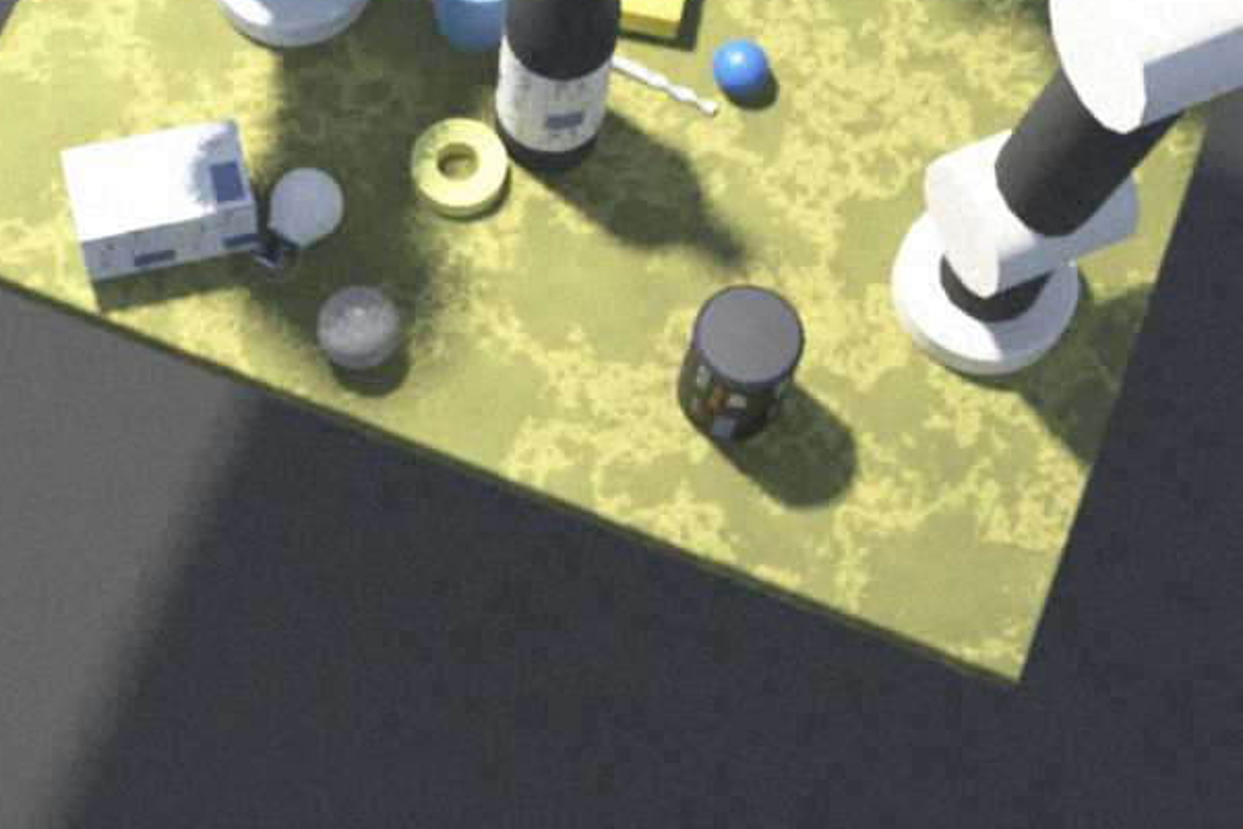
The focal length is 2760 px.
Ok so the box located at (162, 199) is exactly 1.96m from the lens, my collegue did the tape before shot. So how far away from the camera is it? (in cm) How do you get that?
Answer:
Depth ≈ 196.0 cm (your figure)
There's nothing to calculate: the depth is 196.0 cm.
